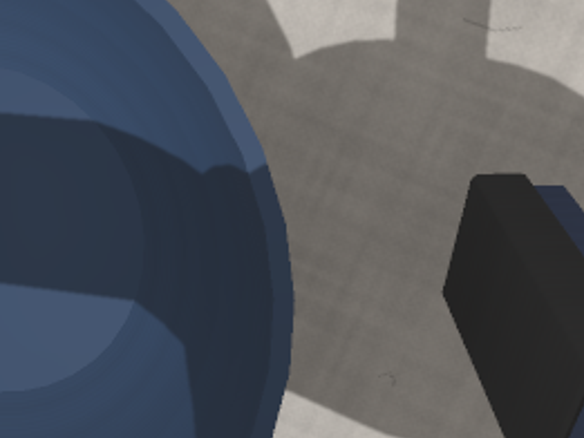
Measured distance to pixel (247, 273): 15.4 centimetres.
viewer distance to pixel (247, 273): 15.4 centimetres.
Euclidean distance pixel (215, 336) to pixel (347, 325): 4.1 centimetres.
